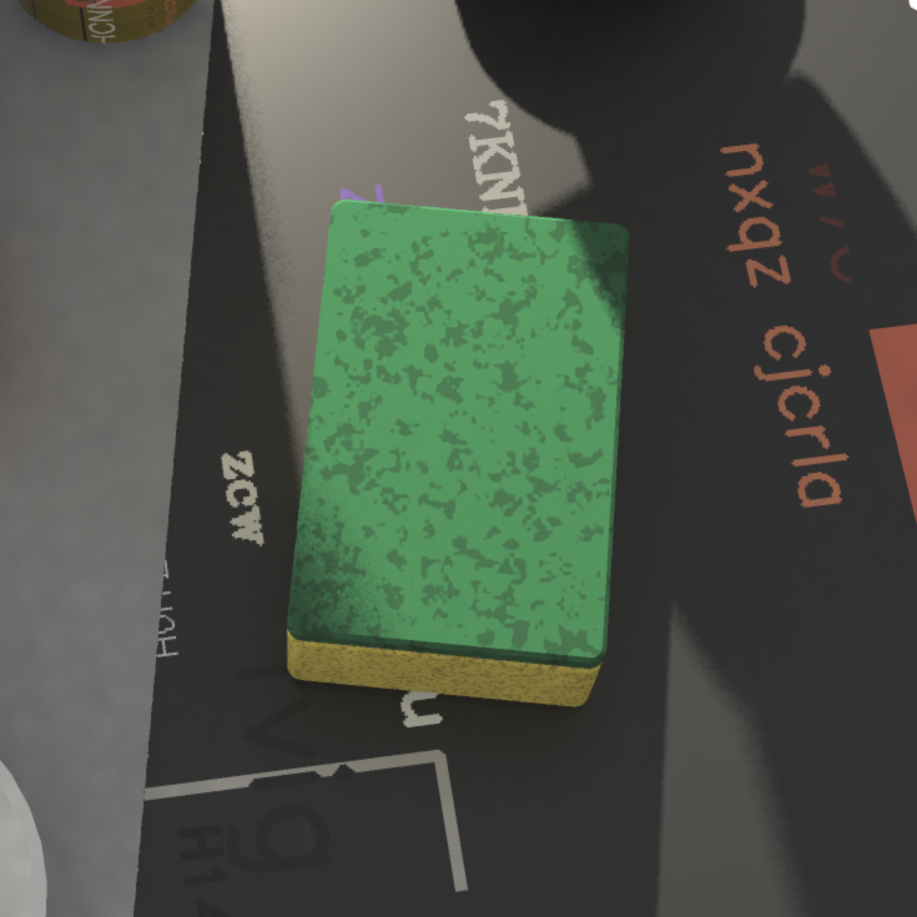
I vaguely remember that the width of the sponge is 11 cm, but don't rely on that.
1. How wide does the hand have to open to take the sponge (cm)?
Somewhere near 6.8 centimeters.
